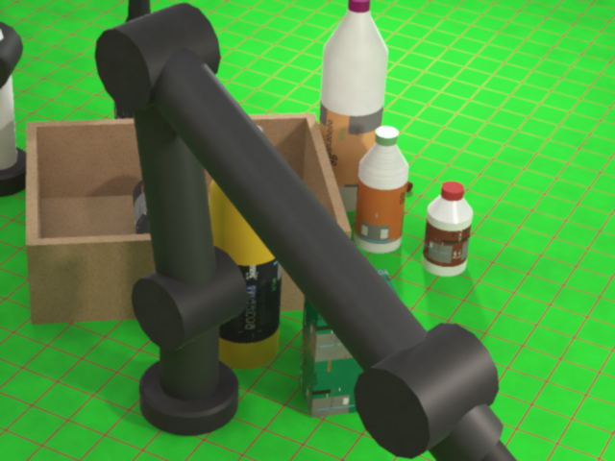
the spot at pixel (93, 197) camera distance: 2.2 m
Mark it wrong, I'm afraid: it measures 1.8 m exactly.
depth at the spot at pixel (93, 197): 1.8 m
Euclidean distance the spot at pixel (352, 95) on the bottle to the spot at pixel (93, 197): 0.3 m
